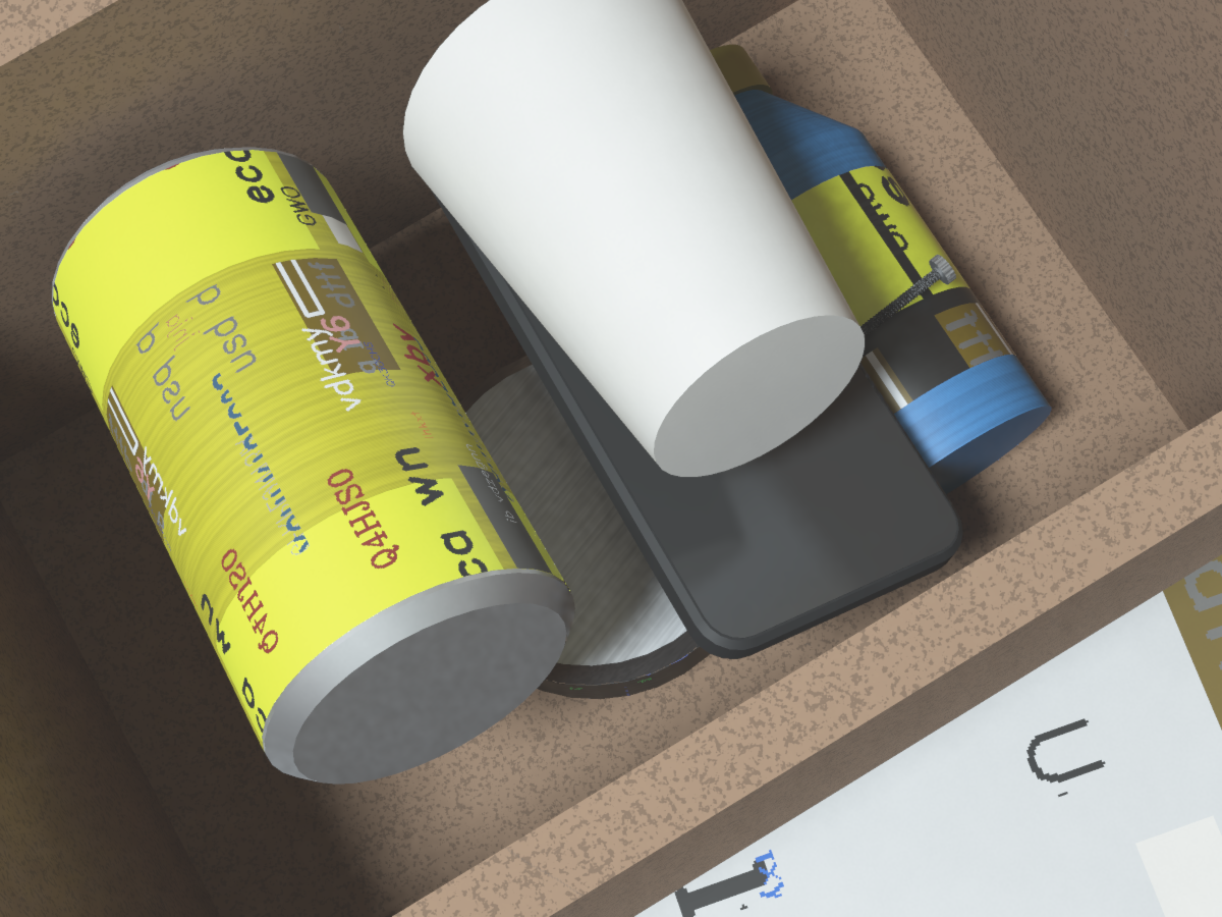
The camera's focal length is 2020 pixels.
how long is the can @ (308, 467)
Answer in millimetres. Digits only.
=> 133
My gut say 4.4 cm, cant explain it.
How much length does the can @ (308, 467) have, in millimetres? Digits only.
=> 133
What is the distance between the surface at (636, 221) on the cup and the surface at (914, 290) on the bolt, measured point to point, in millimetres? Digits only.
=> 108
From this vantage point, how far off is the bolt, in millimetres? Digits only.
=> 470
